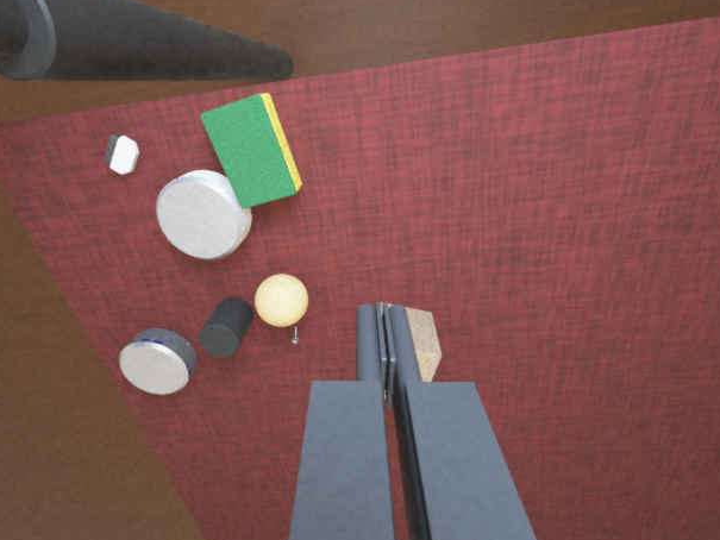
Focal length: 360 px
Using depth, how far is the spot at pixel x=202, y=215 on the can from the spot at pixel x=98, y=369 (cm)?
191.8 centimetres

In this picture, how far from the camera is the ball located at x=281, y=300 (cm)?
36.5 centimetres

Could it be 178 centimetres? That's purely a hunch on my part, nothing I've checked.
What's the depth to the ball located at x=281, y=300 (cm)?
36.5 centimetres

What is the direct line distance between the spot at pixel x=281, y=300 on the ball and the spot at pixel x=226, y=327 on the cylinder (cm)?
6.9 centimetres

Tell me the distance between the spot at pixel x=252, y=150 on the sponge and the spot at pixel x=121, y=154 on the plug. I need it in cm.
13.7 centimetres

